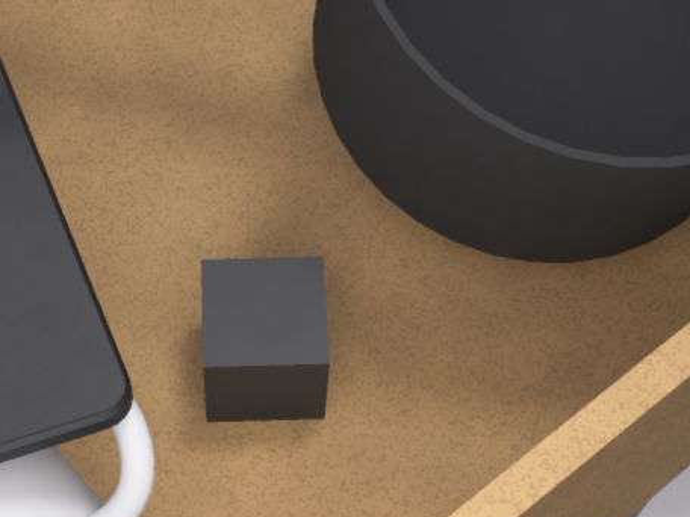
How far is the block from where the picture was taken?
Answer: The camera is 51.4 centimeters from the block.
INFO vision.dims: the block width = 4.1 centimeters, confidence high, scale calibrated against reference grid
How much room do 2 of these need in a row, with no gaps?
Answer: Going by the figure you gave, it's 8.2 centimeters.
